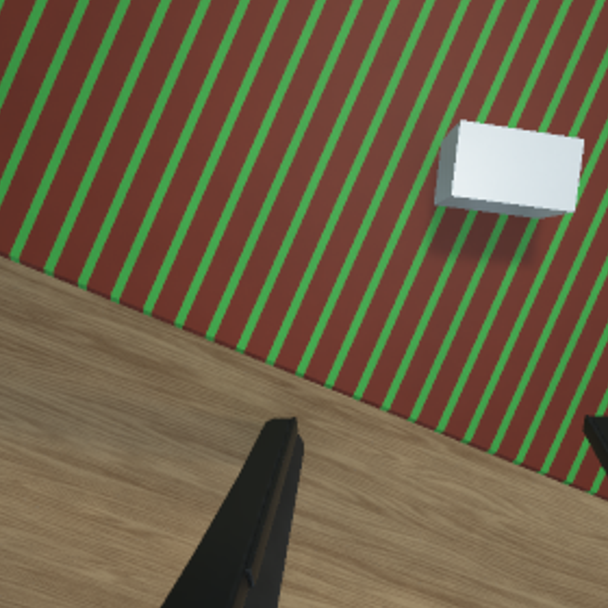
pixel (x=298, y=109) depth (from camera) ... 15.2 cm
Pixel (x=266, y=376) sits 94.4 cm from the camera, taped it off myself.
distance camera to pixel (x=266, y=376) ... 94.4 cm
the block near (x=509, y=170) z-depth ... 12.4 cm
